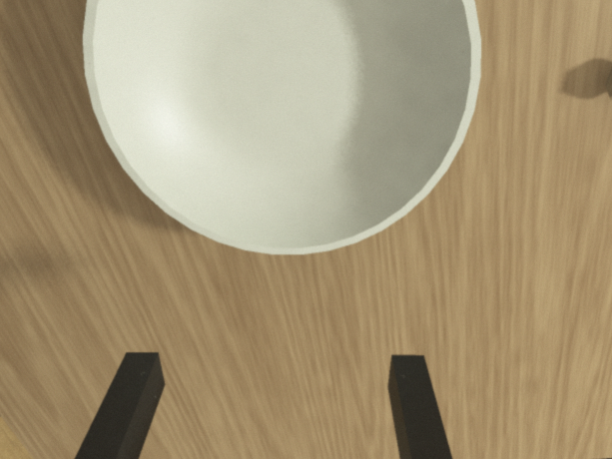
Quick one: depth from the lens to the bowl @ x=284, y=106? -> The bowl @ x=284, y=106 is at a depth of 17.6 centimeters.
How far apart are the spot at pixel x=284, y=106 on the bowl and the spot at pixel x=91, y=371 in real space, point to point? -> A string stretched from the spot at pixel x=284, y=106 on the bowl to the spot at pixel x=91, y=371 would measure 18.1 centimeters.
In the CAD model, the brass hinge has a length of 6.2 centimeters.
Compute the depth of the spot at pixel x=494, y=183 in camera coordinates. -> Seen from the camera, the spot at pixel x=494, y=183 lies at a depth of 19.5 centimeters.
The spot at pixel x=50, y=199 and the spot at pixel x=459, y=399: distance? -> As the crow flies, the spot at pixel x=50, y=199 to the spot at pixel x=459, y=399 is 23 centimeters.
